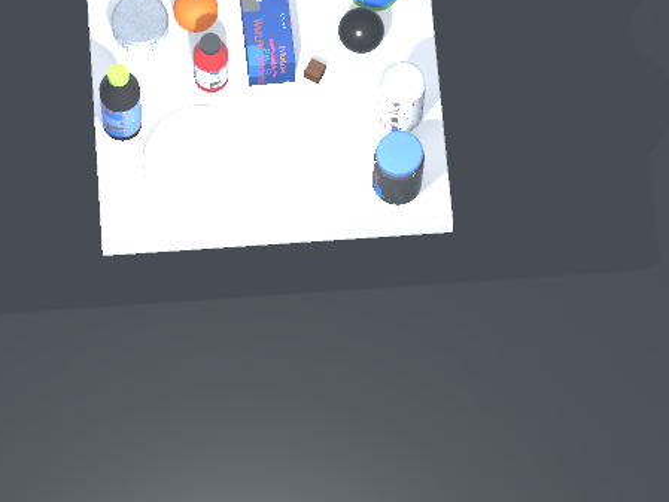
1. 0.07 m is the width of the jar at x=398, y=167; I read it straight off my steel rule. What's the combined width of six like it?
That comes to 0.42 m.
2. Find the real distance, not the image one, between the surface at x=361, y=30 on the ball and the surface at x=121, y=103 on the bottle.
Measured point to point, the surface at x=361, y=30 on the ball and the surface at x=121, y=103 on the bottle are 0.37 m apart.
